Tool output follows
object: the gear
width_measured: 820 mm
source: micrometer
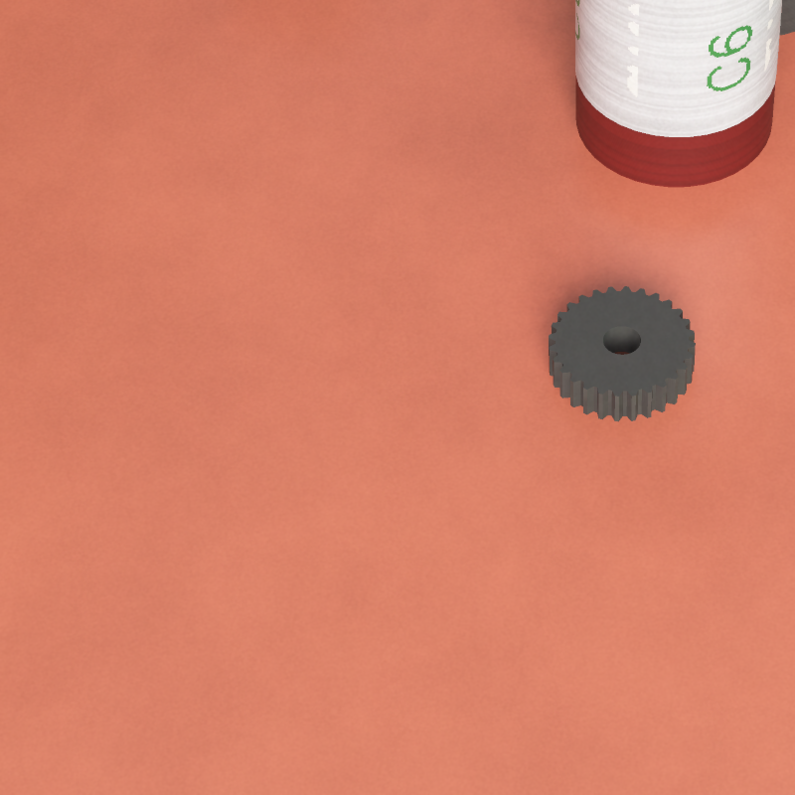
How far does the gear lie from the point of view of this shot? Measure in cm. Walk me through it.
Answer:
820 mm can't be right, so I'll go by the picture.
Physical size ~ 2.9 cm
Endpoints: (549, 353), (694, 353)
Size in the image = 694 - 549 = 145 px
Focal length ~ 2620 px
Distance = focal length * physical size / size in the image = 2620 * 2.9 / 145 = 52.4 cm
